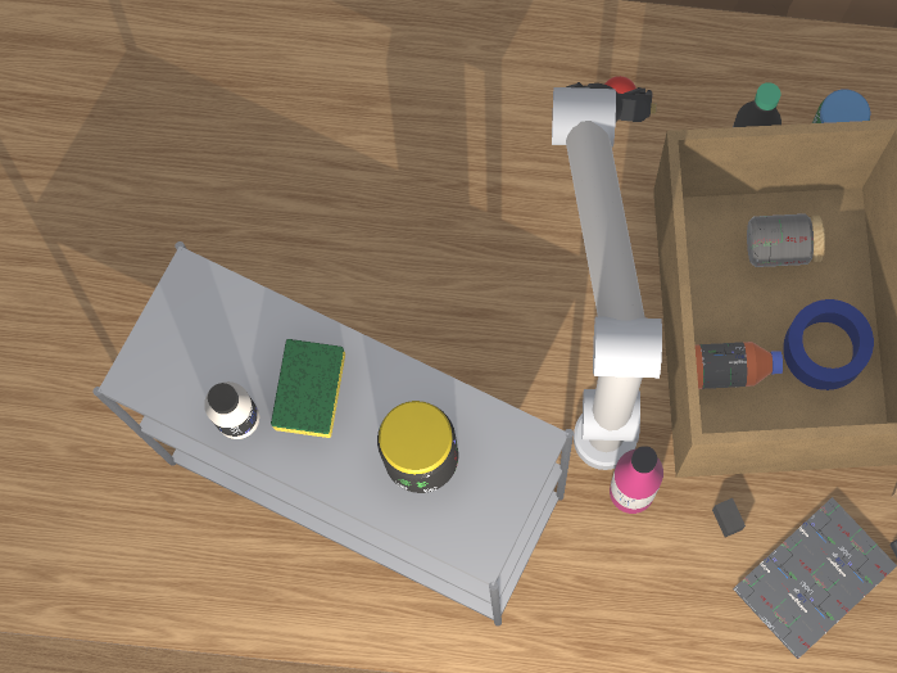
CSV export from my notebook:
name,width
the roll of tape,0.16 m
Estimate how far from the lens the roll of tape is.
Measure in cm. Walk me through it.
Physical size ≈ 16.0 cm (as stated)
Edge pixels: (795, 376), (860, 312)
Apparent size = √((860 − 795)² + (376 − 312)²) = 91 px
Focal length ≈ 1720 px
Depth = focal length × physical size / apparent size = 1720 × 16.0 / 91 = 302.4 cm
